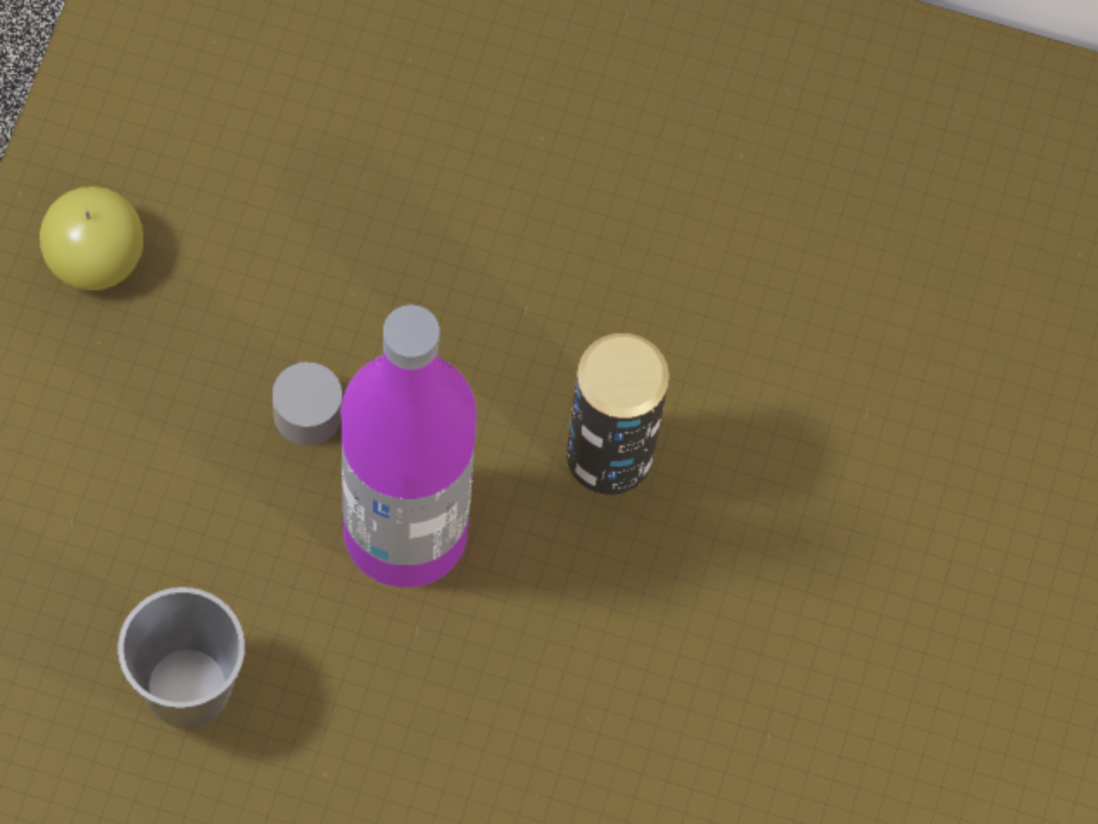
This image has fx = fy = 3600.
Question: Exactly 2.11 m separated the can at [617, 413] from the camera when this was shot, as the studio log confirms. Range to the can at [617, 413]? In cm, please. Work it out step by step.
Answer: Depth ≈ 211.0 cm, as given
So the depth is 211.0 cm.
